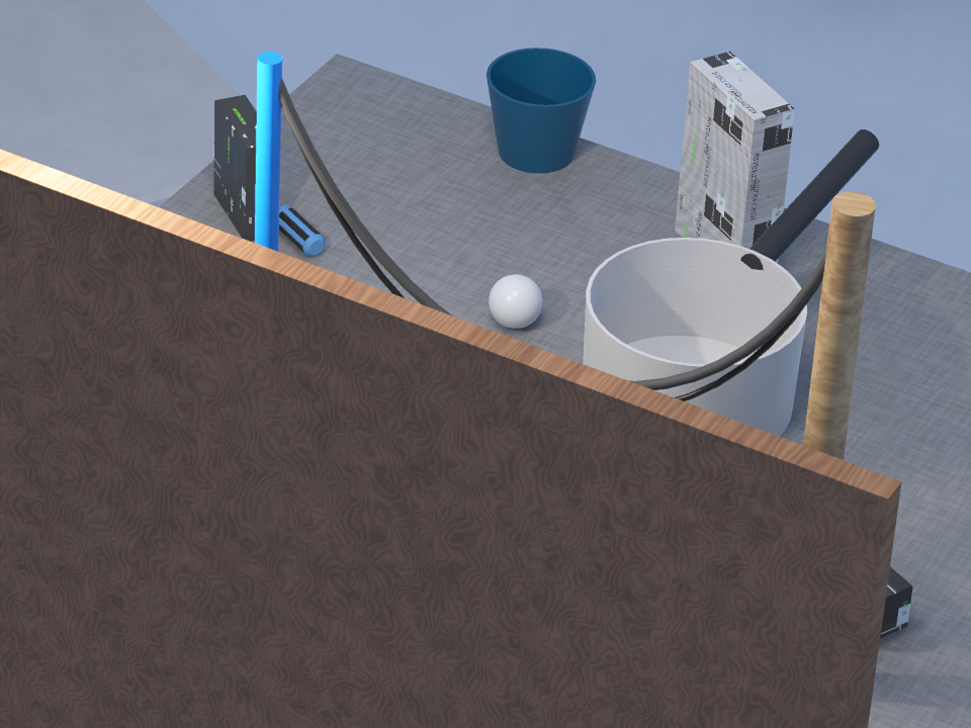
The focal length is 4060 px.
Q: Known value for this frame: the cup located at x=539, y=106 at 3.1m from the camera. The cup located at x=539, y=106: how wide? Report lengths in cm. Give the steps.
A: Depth = 310.0 cm (your figure)
Opposite edges: (492, 110), (587, 110)
Size in pixels = 587 − 492 = 95 px
Actual size = depth × size in pixels / focal length = 310.0 × 95 / 4060 = 7.3 cm
